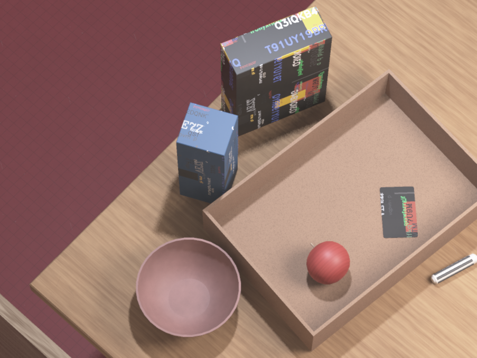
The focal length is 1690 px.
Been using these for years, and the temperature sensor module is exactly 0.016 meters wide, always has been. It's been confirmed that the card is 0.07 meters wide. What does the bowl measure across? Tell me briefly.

0.21 meters

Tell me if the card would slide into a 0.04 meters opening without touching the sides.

No

